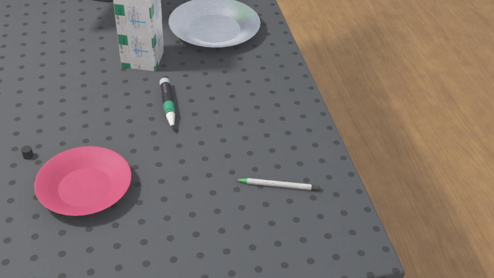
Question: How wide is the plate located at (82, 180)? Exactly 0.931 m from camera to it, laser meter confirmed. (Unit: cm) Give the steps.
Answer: Depth = 93.1 cm (as stated)
Opposite edges: (35, 190), (130, 171)
Size in pixels = √((130 - 35)² + (190 - 171)²) = 97 px
Focal length ≈ 610 px
Physical size = depth · size in pixels / focal length = 93.1 · 97 / 610 = 14.8 cm
